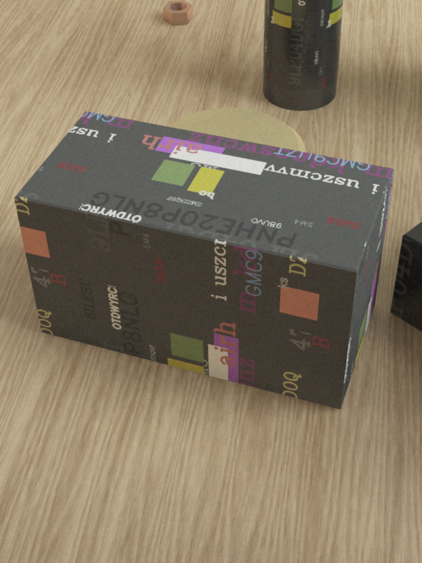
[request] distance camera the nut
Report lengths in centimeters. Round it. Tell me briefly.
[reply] 67 cm, roughly.
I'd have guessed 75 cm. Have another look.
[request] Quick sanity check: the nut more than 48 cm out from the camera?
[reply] Yes.
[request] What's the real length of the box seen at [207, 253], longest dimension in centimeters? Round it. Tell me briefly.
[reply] Probably 17 cm.
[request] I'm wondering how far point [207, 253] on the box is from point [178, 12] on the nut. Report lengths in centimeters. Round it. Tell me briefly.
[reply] Somewhere around 35 cm.
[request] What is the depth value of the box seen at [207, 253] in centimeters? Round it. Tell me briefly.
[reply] Estimated at 38 cm.
